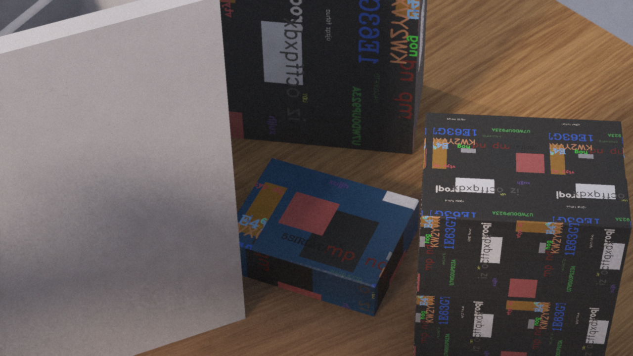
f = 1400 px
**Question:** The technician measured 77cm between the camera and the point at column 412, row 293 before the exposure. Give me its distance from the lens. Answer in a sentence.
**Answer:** Seen from the camera, the point at column 412, row 293 lies at a depth of 77cm.

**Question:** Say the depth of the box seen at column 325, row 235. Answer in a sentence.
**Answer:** The depth of the box seen at column 325, row 235 is 76.7cm.

